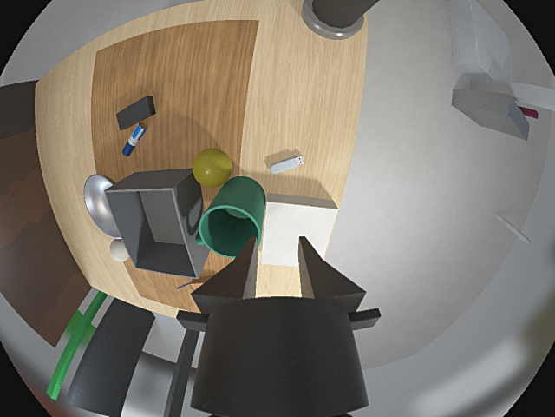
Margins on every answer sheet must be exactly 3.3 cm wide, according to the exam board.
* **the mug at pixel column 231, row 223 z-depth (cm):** 30
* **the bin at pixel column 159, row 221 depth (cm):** 32.7
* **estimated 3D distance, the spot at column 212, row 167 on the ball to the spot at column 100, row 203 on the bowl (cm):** 32.8
